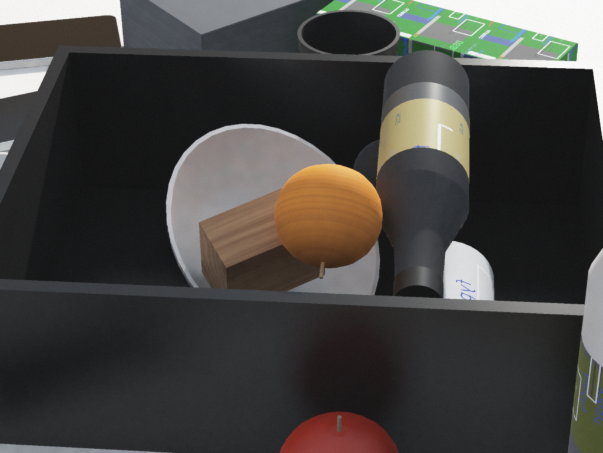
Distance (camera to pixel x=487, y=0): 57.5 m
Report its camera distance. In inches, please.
It looks closer to 57.5 in, so I'd double-check that 57.5 m.
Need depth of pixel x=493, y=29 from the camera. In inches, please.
49.5 in.
